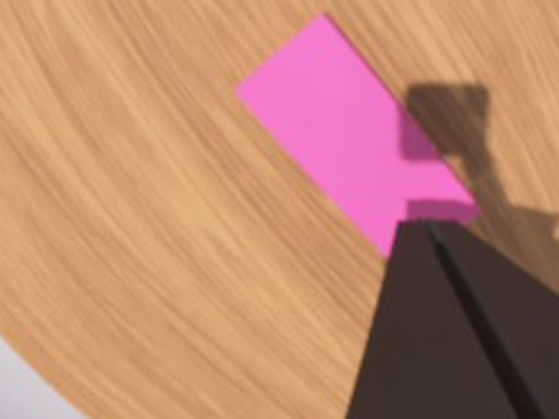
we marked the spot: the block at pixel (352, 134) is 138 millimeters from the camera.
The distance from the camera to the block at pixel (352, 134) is 138 millimeters.
